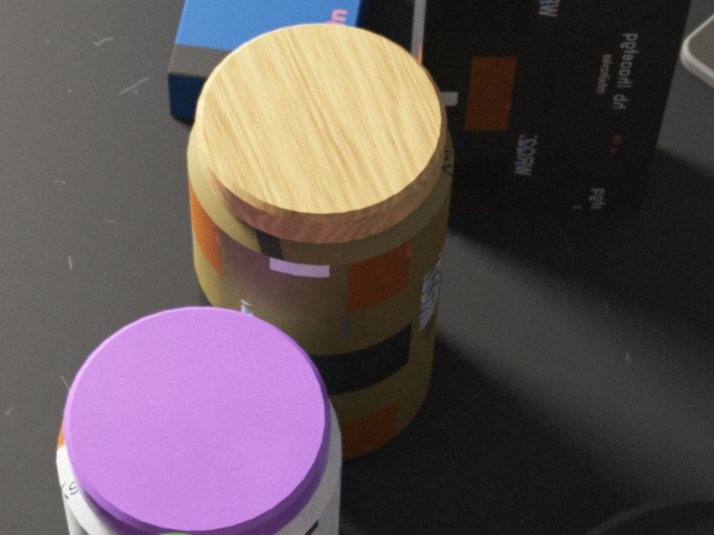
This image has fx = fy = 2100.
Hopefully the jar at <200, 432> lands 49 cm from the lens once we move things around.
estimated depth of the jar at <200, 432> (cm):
62.7
